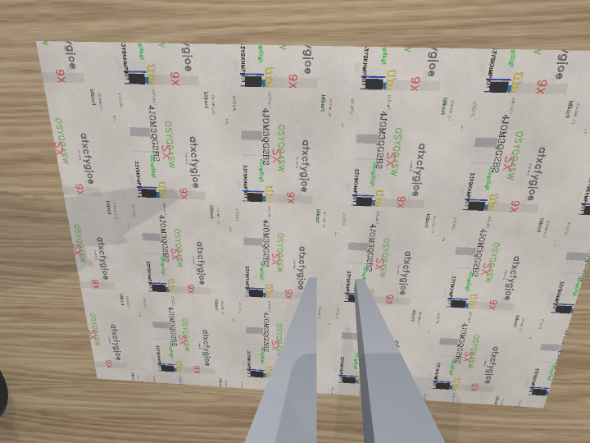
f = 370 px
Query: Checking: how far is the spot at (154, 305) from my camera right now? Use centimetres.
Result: approximately 23.2 cm
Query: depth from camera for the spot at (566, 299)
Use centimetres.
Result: approximately 21.3 cm
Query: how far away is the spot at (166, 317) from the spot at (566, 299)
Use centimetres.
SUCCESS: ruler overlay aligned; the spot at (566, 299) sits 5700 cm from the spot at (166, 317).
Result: Roughly 24 cm. The 5700 cm figure must have the wrong number or unit.
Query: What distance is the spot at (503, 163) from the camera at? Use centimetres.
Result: approximately 19.1 cm
